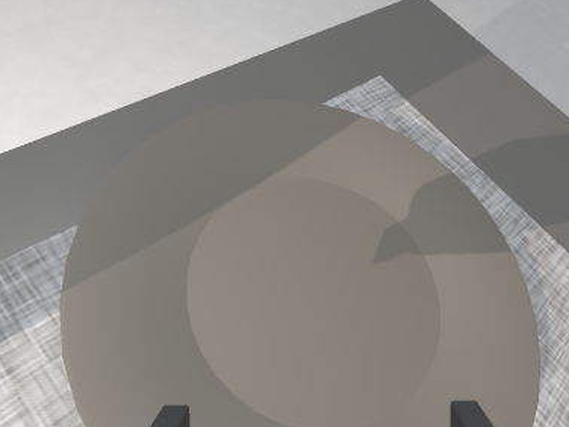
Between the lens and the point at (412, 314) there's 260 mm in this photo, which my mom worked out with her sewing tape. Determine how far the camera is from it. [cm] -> 26 centimetres
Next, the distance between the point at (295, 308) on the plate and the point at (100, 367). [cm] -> roughly 9.8 centimetres
